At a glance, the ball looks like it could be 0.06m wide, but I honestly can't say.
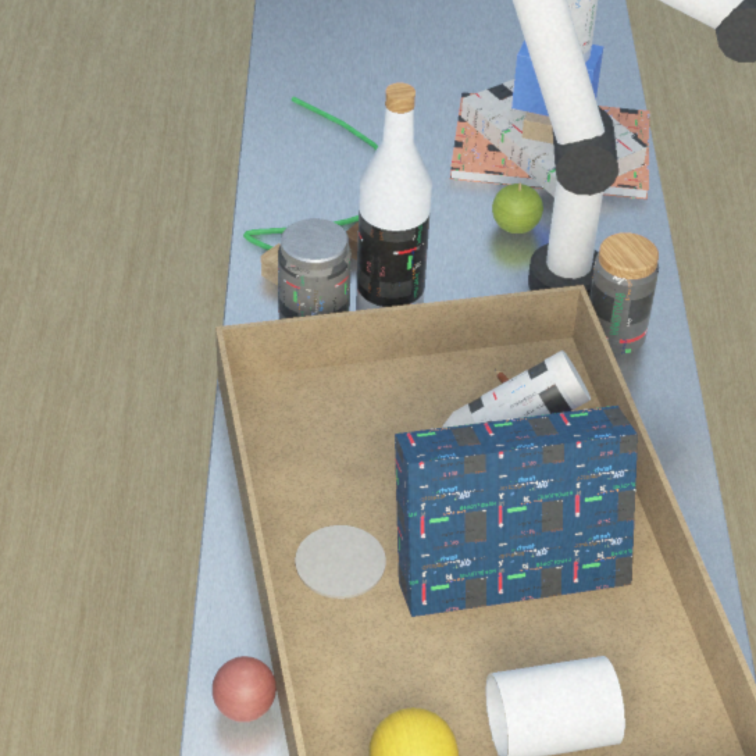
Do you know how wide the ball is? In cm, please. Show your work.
Depth ~ 151.1 cm
Opposite edges: (221, 711), (267, 665)
Apparent size = sqrt((267 - 221)**2 + (711 - 665)**2) = 65 px
Focal length ~ 1730 px
Real size = depth * apparent size / focal length = 151.1 * 65 / 1730 = 5.7 cm
